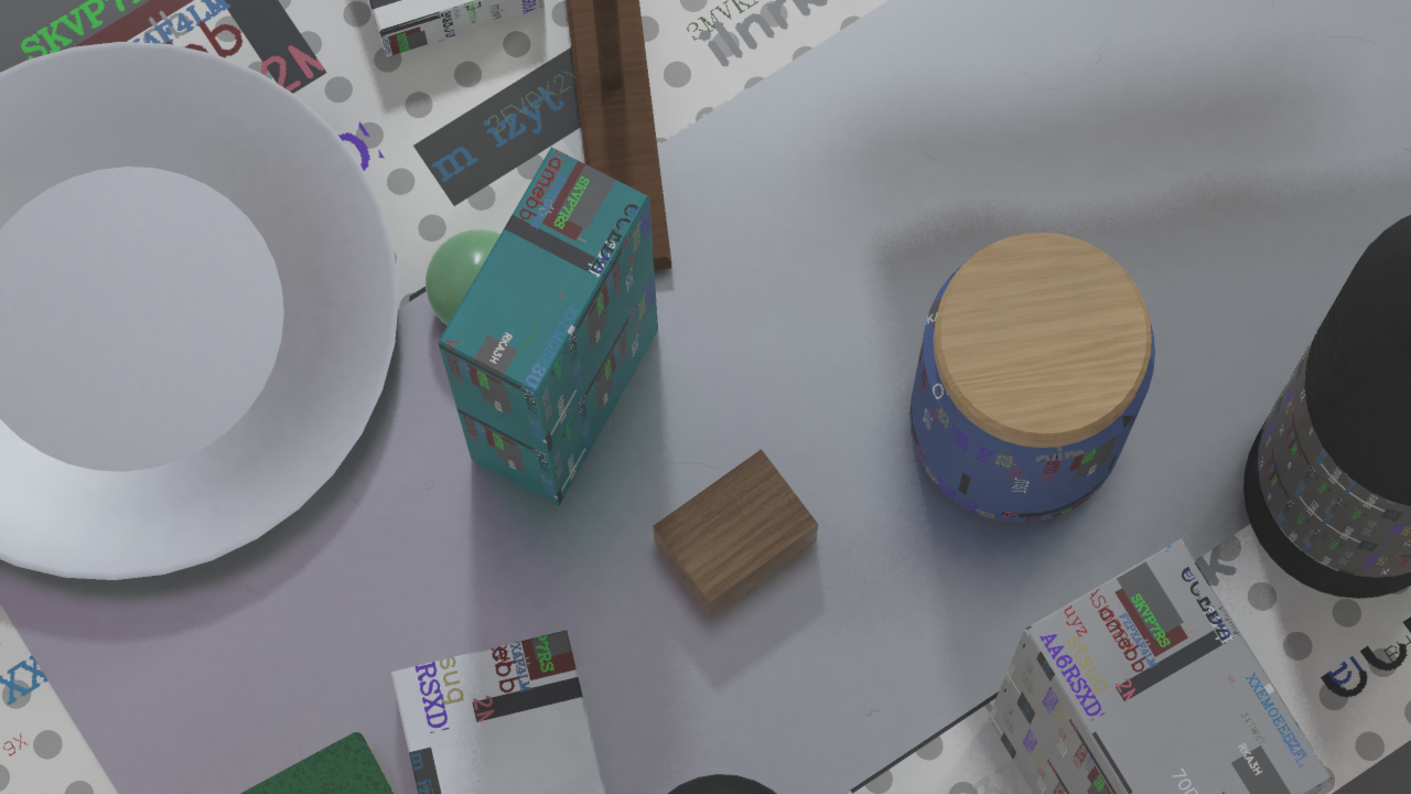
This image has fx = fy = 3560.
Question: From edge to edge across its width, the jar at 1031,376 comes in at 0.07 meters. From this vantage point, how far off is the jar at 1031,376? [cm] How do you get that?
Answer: Physical size = 7.0 cm (as stated)
Endpoints: (921, 346), (1140, 408)
Size in the image = √((1140 − 921)² + (408 − 346)²) = 228 px
Distance from the camera = focal length × physical size / size in the image = 3560 × 7.0 / 228 = 109.3 cm
